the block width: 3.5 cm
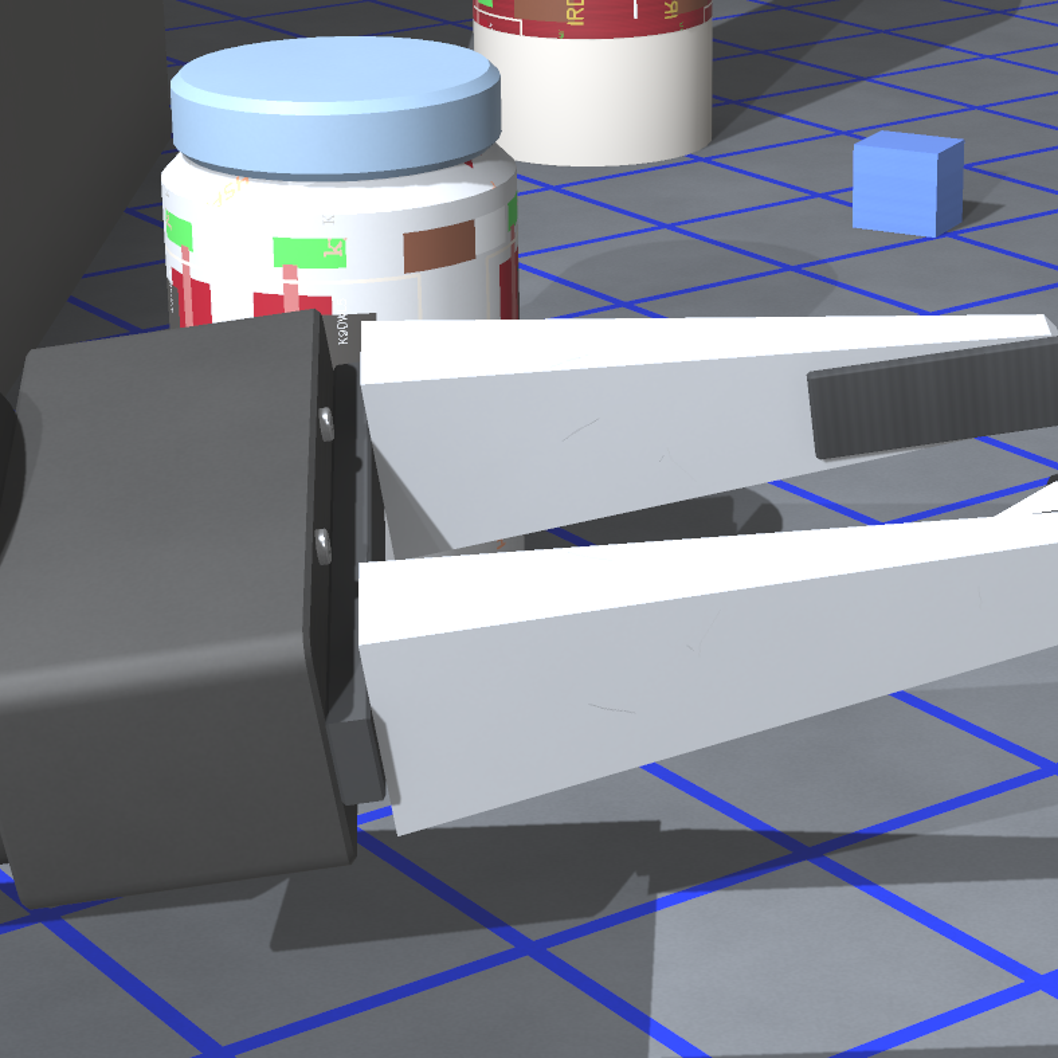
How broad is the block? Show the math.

Actual span = 3.5 cm, as given
Answer: 3.5 cm
